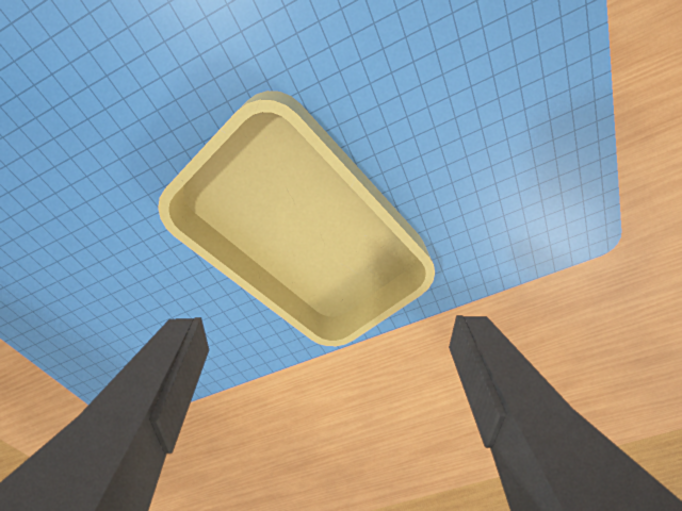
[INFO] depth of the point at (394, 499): 53.4 cm
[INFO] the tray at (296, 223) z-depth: 29.2 cm
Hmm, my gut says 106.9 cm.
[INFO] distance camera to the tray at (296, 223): 29.2 cm
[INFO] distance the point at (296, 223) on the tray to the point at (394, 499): 45.8 cm
